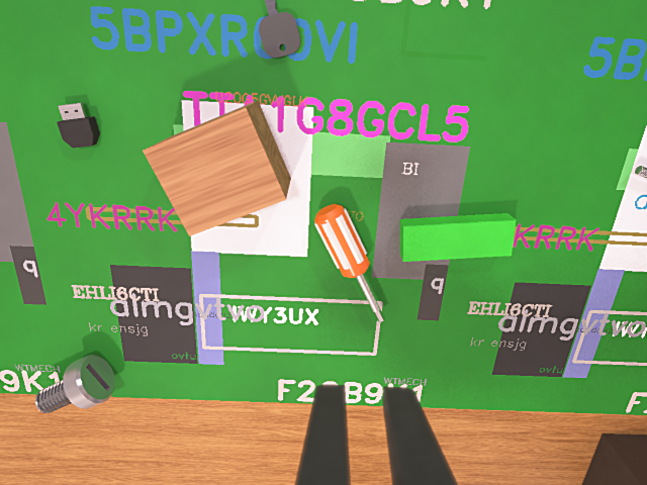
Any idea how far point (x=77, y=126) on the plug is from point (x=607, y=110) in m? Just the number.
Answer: 0.336
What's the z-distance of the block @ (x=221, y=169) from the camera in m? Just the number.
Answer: 0.241
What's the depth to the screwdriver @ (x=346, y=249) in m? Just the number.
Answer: 0.291
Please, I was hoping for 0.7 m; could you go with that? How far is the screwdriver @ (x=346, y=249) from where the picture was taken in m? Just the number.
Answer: 0.291
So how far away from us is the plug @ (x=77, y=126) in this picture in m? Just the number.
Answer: 0.27
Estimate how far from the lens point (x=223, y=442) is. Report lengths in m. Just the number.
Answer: 1.335
